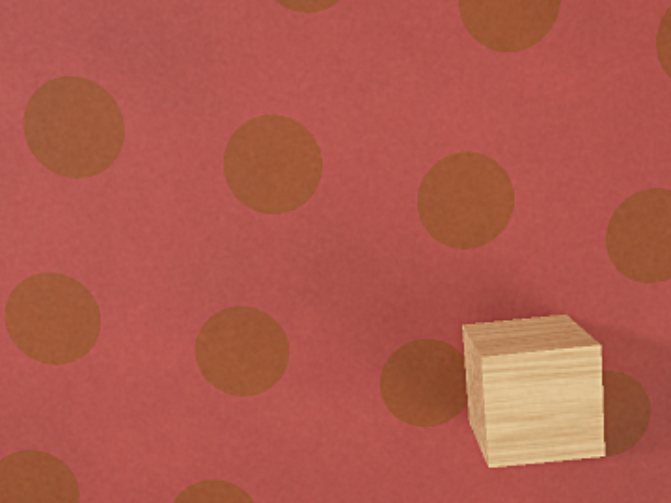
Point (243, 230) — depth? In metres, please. 0.2 m.
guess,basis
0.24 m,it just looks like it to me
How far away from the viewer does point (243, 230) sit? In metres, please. 0.2 m.
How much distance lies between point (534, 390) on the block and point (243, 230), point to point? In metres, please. 0.08 m.
